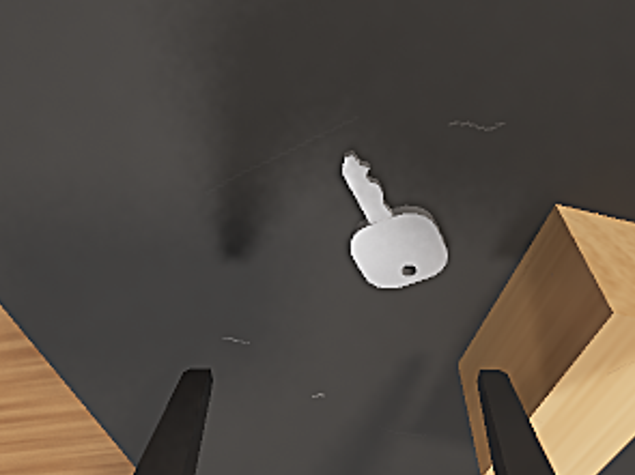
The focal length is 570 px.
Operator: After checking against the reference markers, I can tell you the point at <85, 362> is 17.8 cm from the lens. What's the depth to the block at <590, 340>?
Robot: 11.3 cm
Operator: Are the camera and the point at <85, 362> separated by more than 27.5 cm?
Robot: No
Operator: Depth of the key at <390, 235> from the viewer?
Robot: 13.9 cm
